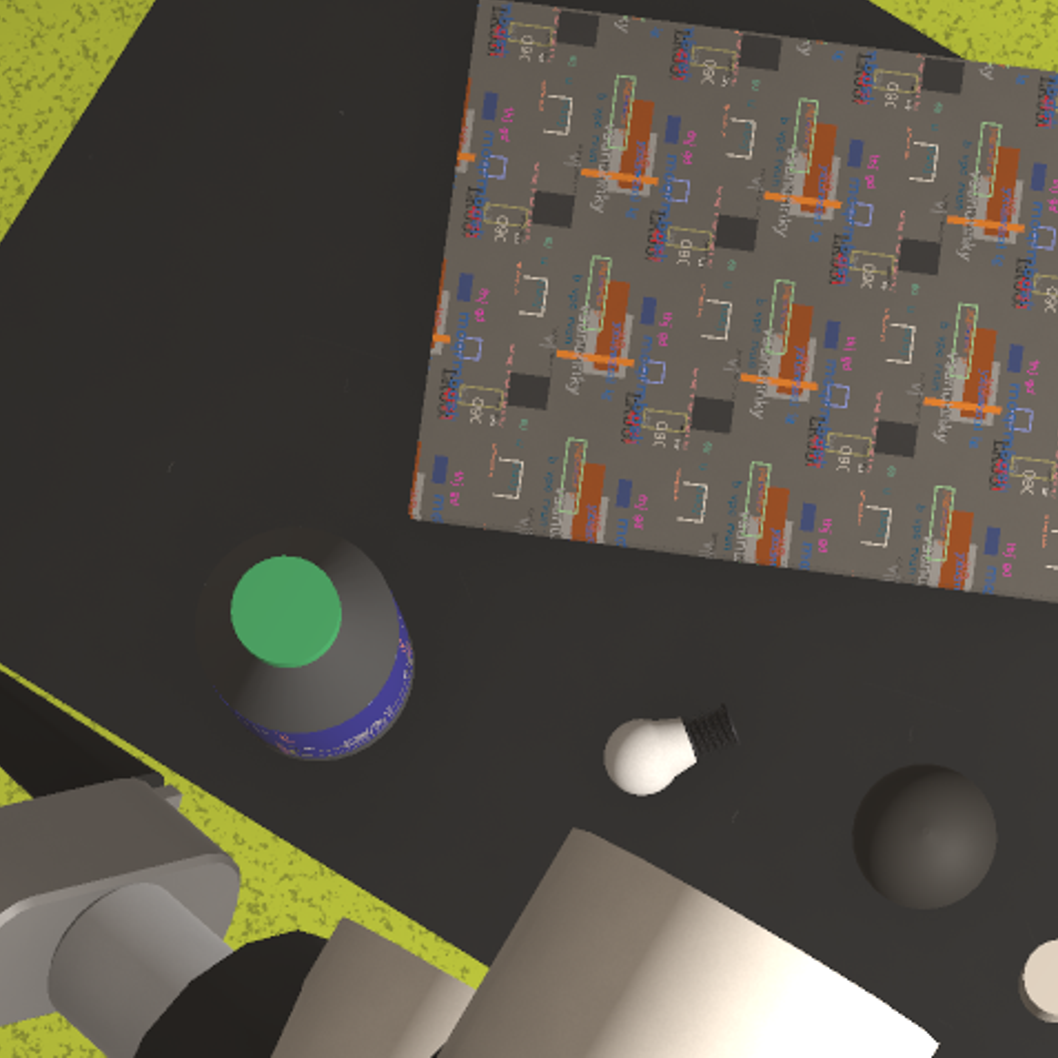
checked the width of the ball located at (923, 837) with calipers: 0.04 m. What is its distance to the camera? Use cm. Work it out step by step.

Actual size = 4.0 cm (given)
Opposite edges: (852, 836), (994, 836)
Size in the image = 994 − 852 = 142 px
Focal length ≈ 8170 px
Distance from the camera = focal length × actual size / size in the image = 8170 × 4.0 / 142 = 230.1 cm
